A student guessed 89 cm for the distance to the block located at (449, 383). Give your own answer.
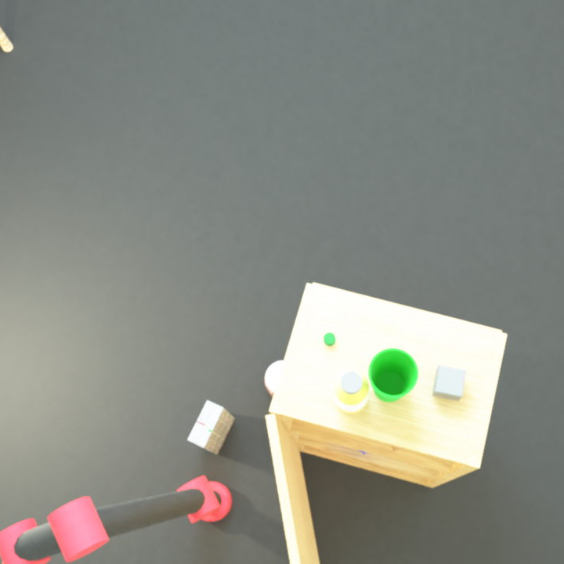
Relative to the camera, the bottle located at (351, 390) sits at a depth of 100 cm.
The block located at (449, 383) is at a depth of 108 cm.
